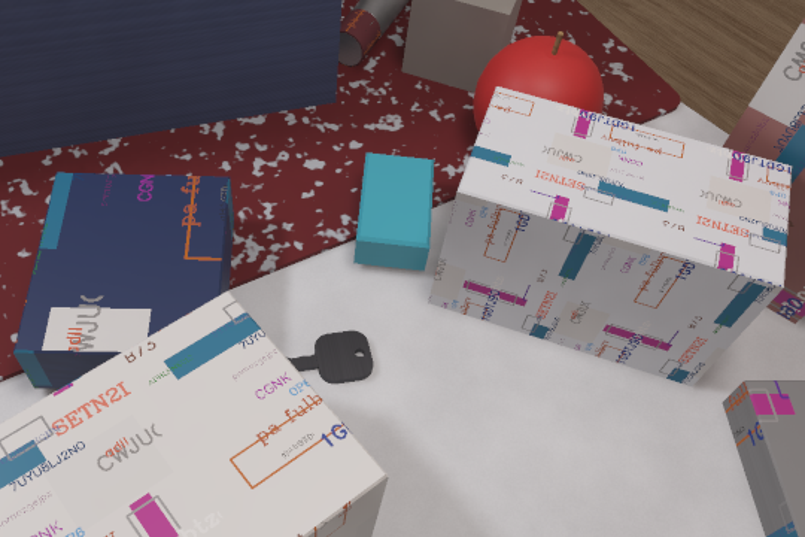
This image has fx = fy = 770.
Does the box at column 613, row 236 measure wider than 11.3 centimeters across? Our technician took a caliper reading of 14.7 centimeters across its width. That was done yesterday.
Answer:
yes
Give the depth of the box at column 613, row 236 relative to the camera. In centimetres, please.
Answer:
34.4
